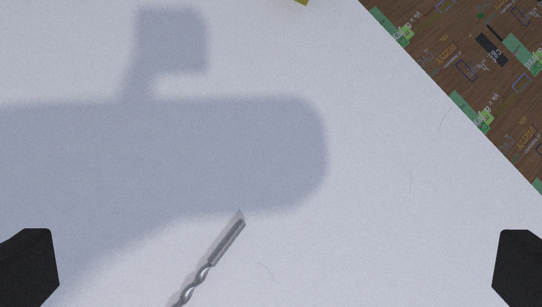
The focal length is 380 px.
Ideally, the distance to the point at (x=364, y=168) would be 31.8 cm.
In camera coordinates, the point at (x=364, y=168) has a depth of 29.5 cm.
